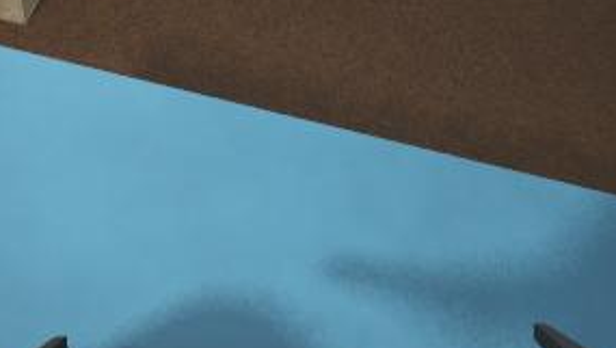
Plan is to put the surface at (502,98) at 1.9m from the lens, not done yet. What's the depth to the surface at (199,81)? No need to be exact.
1.53m.
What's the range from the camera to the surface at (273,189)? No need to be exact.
0.27m.
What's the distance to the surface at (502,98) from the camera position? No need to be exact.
1.77m.
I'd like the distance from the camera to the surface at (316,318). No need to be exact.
0.25m.
